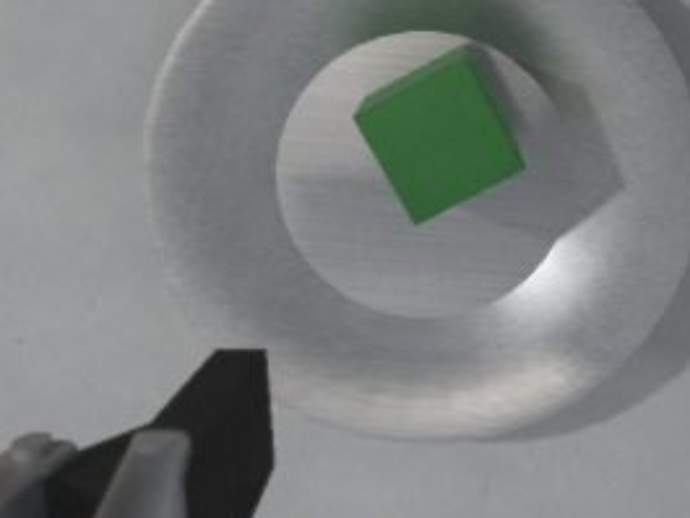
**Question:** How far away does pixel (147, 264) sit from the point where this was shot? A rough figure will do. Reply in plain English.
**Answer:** 11 inches or so.

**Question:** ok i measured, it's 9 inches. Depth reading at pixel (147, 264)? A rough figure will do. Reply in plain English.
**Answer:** That's 9 inches.

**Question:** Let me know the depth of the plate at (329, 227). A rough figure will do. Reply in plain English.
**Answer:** The camera is 9 inches from the plate at (329, 227).

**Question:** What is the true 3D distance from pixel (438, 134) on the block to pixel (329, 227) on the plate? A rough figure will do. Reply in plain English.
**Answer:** I get 2 inches.

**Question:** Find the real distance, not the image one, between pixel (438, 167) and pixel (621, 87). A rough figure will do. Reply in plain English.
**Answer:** Straight line: 2 inches.

